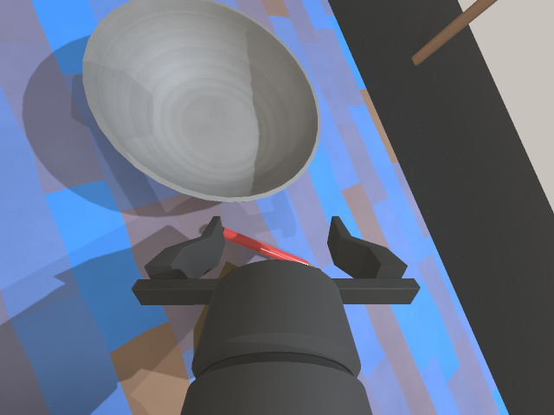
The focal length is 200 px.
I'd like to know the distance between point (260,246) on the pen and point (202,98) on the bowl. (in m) 0.134 m.
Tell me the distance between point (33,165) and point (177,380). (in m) 0.164 m.
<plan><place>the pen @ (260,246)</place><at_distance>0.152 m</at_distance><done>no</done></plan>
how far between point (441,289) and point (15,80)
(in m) 0.432 m.
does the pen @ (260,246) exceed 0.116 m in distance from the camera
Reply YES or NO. YES.
